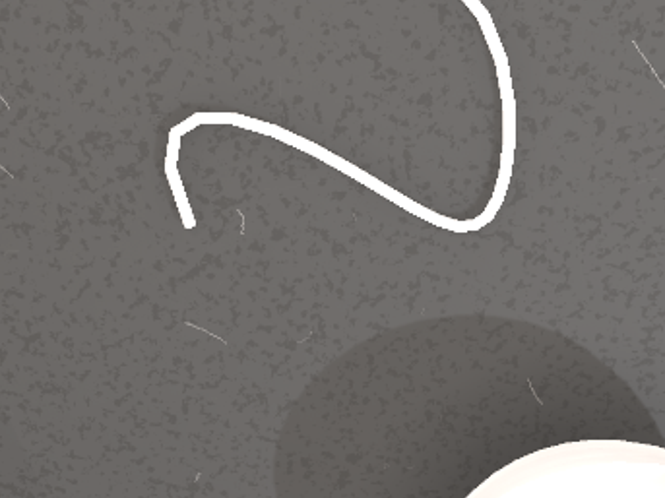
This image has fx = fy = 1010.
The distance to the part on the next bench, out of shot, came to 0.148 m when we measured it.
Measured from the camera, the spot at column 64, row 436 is 0.4 m away.
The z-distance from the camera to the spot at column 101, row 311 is 0.375 m.
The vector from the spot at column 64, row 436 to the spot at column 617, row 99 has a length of 0.246 m.
